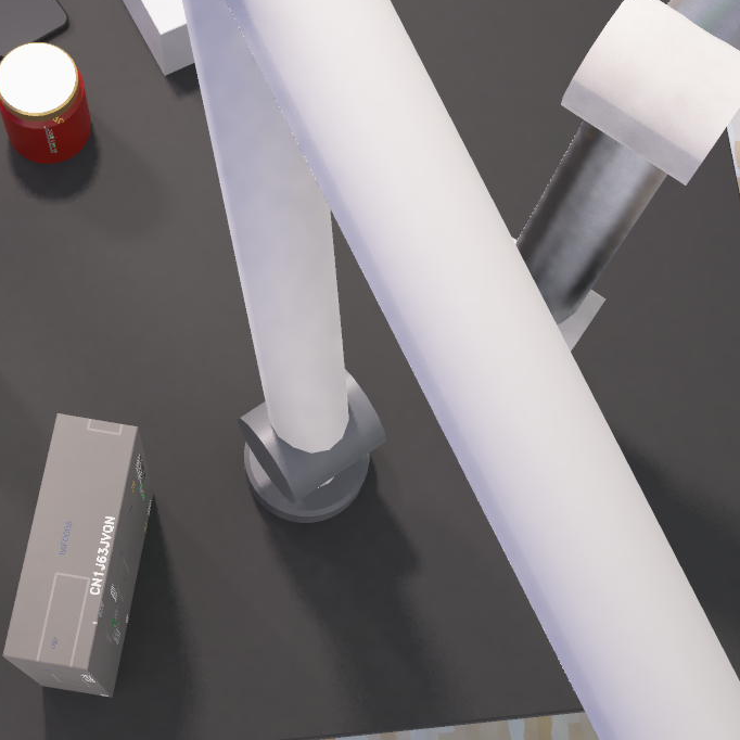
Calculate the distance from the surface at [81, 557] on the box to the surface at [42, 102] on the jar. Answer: 41.3 cm
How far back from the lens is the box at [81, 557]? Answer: 103.4 cm
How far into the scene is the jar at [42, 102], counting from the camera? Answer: 125.6 cm
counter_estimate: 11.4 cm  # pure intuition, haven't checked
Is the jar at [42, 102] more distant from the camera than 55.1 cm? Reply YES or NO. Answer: YES
